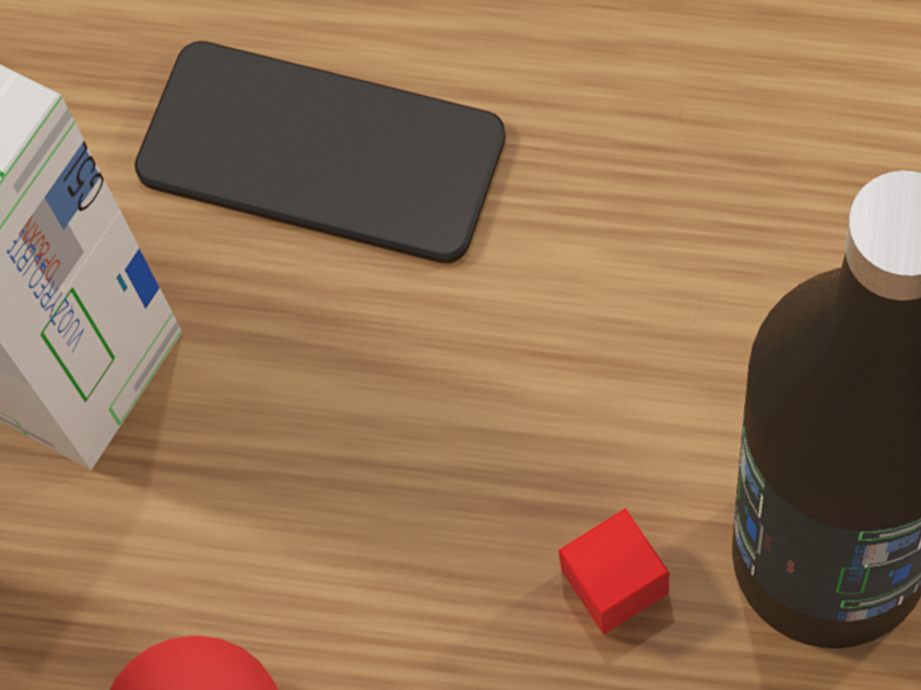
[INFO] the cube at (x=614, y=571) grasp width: 32 millimeters
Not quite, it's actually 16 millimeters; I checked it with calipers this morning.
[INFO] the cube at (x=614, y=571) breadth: 16 millimeters
